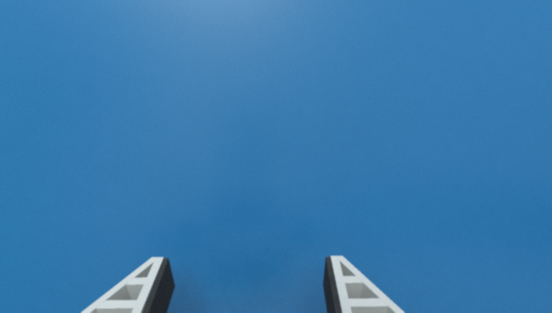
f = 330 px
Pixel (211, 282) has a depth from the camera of 0.135 m.
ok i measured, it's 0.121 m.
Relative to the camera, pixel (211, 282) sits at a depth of 0.121 m.
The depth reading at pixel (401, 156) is 0.122 m.
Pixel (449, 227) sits 0.126 m from the camera.
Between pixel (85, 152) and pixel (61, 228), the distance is 0.028 m.
